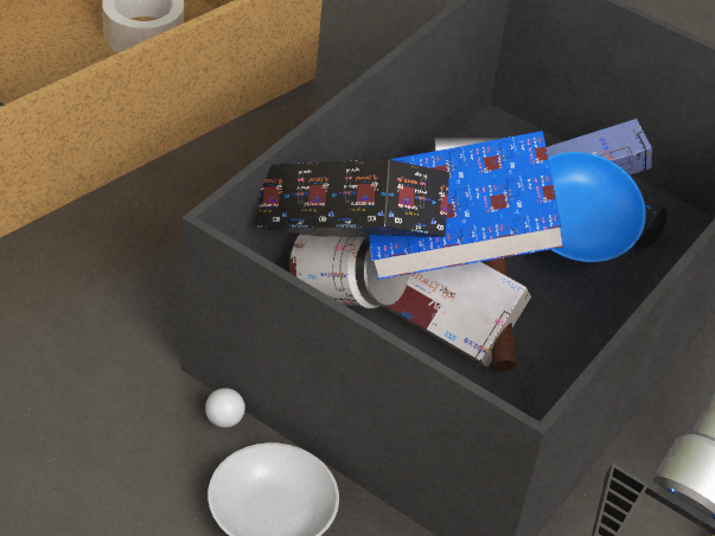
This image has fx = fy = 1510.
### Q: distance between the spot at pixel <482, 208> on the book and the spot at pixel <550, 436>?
0.28 m

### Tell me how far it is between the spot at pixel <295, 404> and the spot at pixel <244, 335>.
0.09 m

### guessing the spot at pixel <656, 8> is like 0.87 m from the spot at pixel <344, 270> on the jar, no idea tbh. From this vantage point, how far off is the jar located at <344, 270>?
1.54 m

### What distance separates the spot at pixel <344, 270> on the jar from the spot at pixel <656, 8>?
0.8 m

